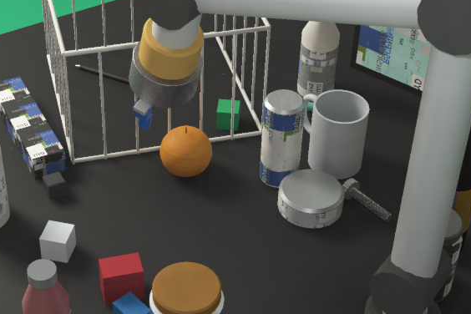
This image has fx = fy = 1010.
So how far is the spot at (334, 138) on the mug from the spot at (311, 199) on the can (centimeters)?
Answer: About 9.4 cm
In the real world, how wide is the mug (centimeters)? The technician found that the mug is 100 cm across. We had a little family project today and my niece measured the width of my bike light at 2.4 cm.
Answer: I think there's been a mix-up: it looks like 7.4 cm, not 100 cm.
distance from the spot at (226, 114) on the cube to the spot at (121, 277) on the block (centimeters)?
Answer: About 35.5 cm
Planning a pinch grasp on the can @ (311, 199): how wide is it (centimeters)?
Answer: About 8.4 cm
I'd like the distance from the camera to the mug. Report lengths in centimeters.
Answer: About 134.5 cm
